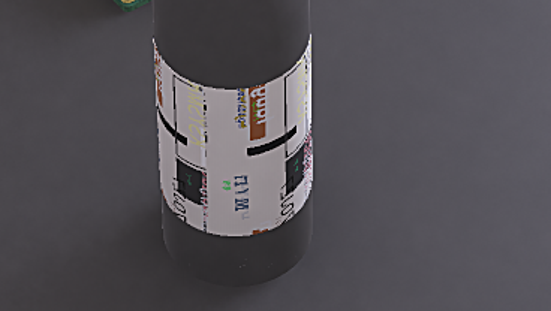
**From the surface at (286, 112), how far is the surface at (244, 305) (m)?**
0.12

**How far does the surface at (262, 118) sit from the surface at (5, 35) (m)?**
0.25

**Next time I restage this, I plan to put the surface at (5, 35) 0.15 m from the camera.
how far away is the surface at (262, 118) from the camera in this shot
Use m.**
2.34

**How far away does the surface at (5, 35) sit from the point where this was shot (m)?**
2.54

